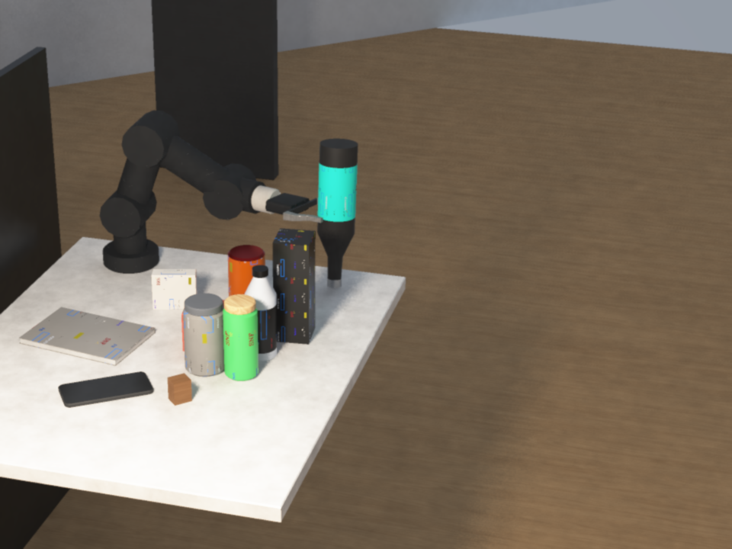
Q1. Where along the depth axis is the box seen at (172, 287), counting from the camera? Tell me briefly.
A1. 297 cm, roughly.

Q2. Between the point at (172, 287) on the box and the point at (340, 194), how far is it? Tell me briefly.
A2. About 38 cm apart.

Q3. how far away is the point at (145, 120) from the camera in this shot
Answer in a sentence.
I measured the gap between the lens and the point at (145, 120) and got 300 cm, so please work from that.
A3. It's 300 cm away.

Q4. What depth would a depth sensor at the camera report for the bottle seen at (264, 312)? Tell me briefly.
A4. Depth: 275 cm.

